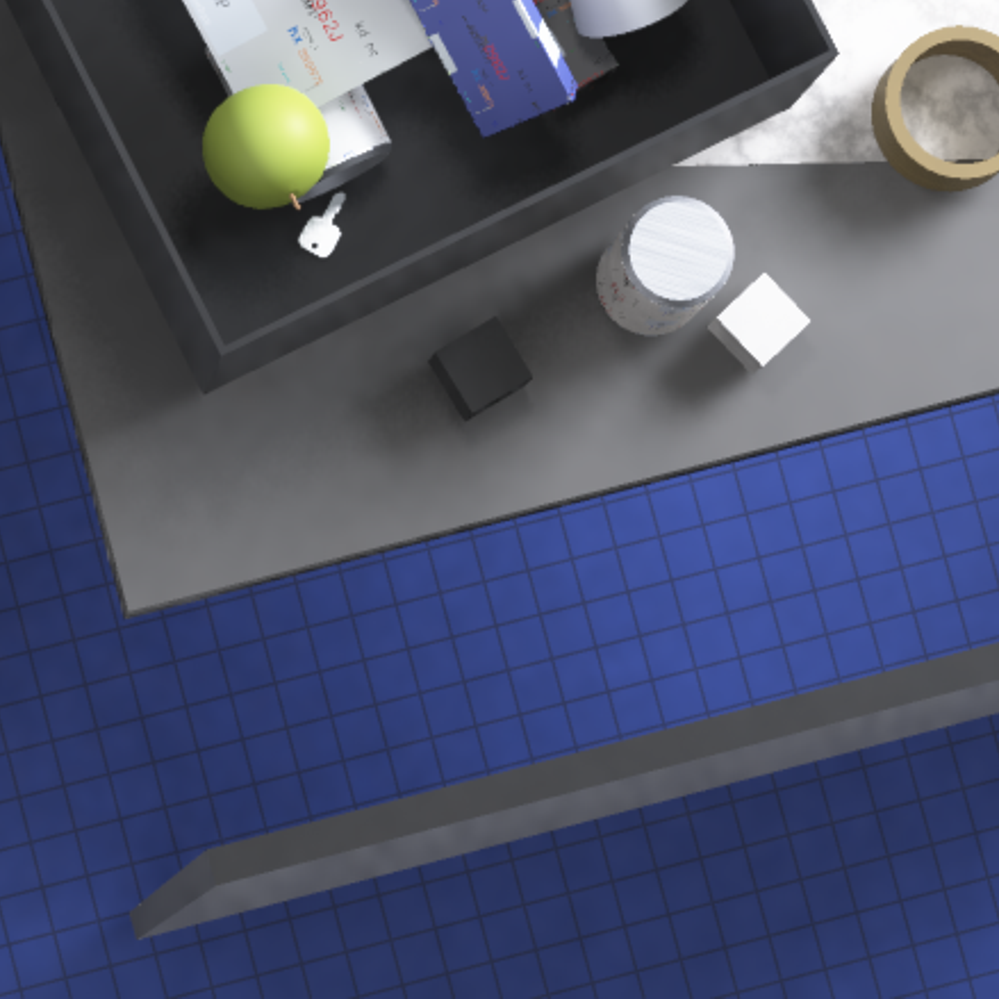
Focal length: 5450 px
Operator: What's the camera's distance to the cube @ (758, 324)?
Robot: 3.25 m
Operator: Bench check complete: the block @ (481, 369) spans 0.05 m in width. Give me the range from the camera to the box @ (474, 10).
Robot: 3.42 m
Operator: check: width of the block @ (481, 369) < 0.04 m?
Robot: No
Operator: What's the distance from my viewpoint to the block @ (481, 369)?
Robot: 3.49 m
